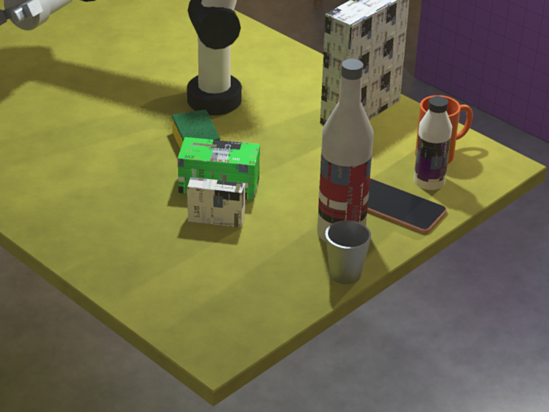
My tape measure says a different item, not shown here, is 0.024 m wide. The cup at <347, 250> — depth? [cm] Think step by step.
Actual span ≈ 5.6 cm
Opposite edges: (328, 252), (366, 252)
Span in the image = 366 - 328 = 38 px
Focal length ≈ 1340 px
Depth = focal length * actual span / span in the image = 1340 * 5.6 / 38 = 197.5 cm
